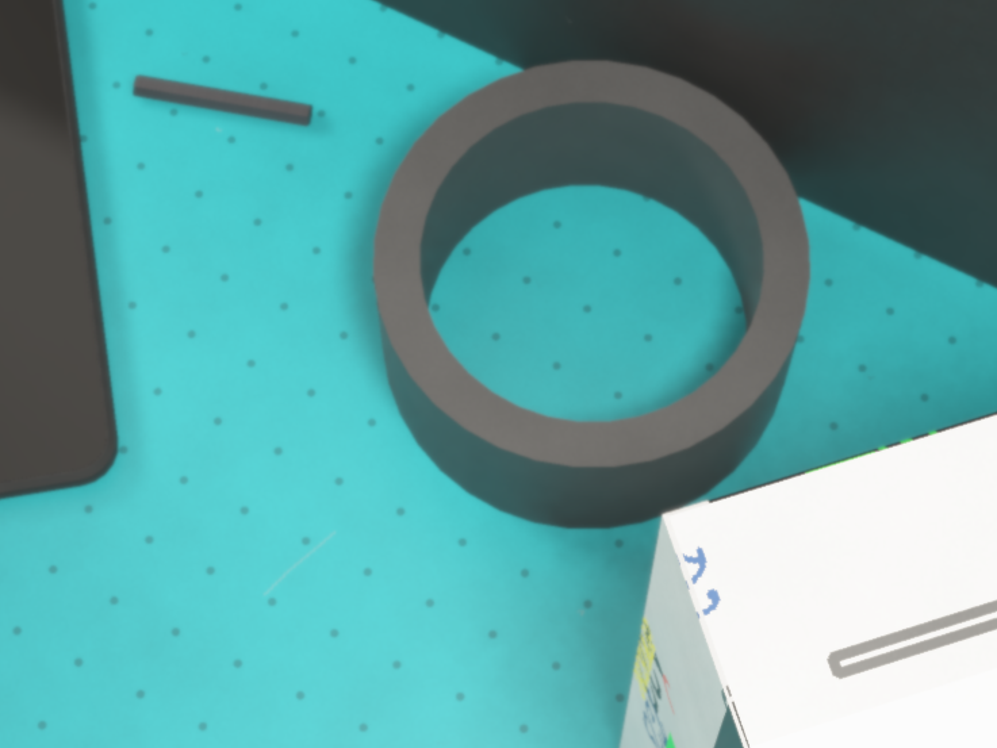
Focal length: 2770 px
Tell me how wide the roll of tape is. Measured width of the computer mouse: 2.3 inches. 3.7 inches.
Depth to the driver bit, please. 26.4 inches.
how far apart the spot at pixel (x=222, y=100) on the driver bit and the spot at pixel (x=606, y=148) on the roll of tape 3.8 inches.
